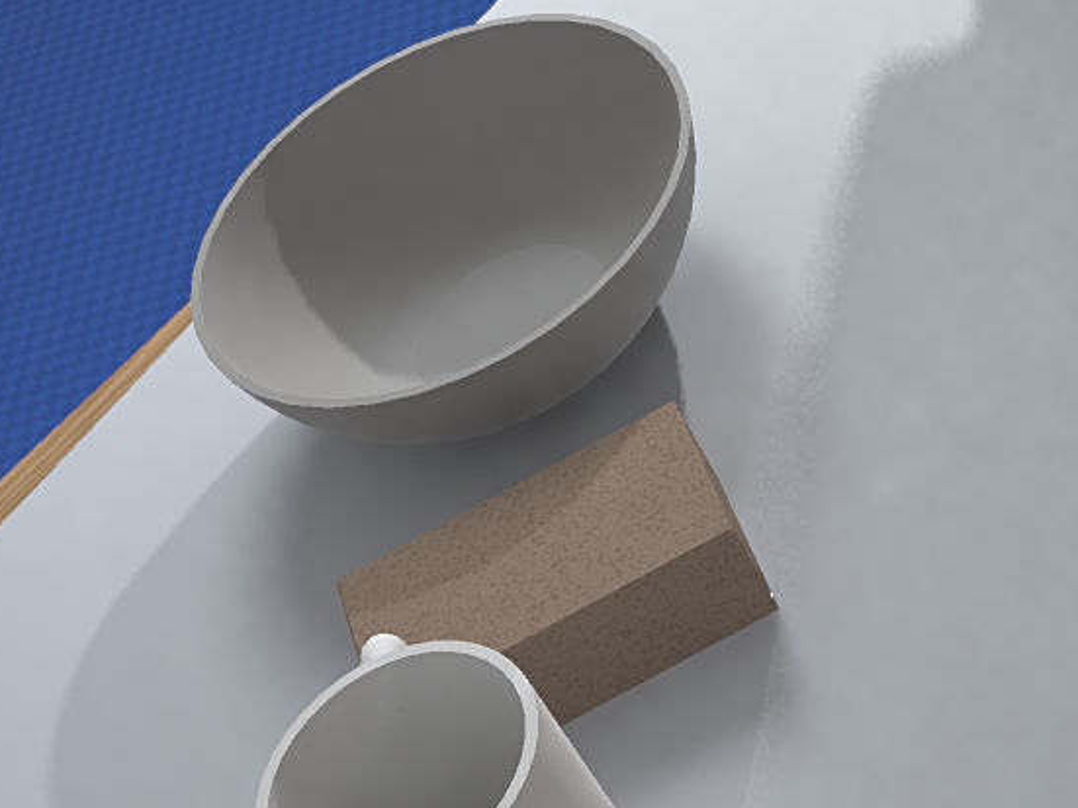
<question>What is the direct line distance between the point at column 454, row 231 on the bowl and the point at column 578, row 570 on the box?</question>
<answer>19.2 cm</answer>
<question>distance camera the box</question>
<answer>76.9 cm</answer>
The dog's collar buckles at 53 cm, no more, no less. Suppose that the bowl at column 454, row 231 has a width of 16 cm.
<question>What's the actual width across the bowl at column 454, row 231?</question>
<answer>16 cm</answer>
